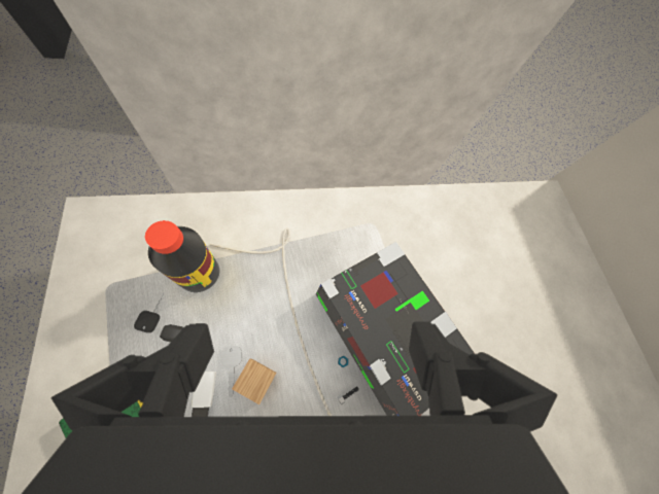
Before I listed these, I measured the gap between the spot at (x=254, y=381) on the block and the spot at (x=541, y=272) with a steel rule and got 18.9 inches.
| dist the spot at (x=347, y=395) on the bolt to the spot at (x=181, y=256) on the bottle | 10.1 inches. |
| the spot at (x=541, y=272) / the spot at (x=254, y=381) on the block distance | 18.9 inches. |
